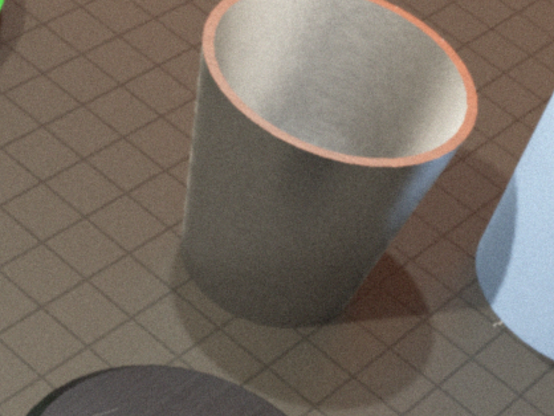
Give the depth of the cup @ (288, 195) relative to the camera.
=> 0.451 m, roughly.
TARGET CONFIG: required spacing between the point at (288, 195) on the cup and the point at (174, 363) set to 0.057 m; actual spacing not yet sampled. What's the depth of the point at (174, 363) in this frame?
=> I'd say 0.475 m.
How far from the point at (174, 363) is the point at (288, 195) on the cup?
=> Roughly 0.061 m in a straight line.
